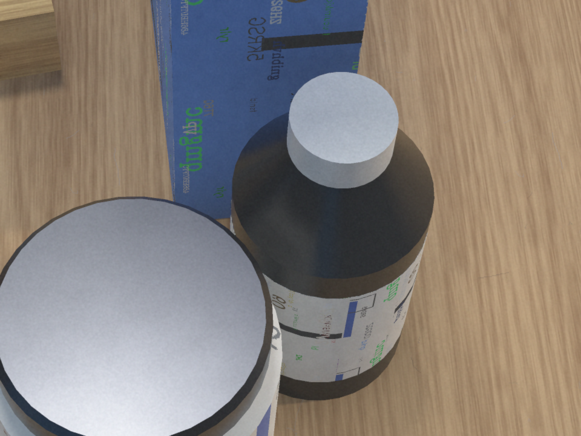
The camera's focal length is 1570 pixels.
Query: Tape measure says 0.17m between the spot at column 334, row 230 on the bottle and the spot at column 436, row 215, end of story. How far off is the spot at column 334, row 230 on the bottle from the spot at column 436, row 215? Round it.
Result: 0.17m
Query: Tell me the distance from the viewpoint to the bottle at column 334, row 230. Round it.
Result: approximately 0.59m
